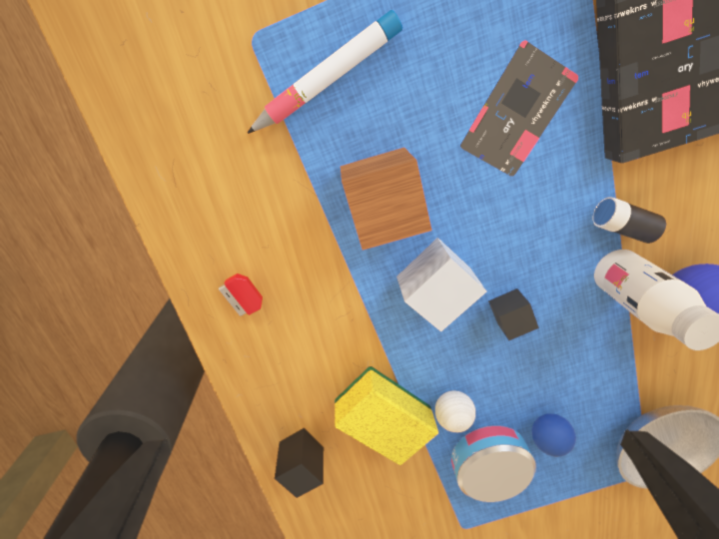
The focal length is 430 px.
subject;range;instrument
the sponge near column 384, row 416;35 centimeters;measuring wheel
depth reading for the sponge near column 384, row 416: 35 centimeters
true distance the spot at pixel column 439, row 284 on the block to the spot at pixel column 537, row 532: 37 centimeters
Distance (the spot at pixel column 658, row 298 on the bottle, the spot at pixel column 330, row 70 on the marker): 26 centimeters
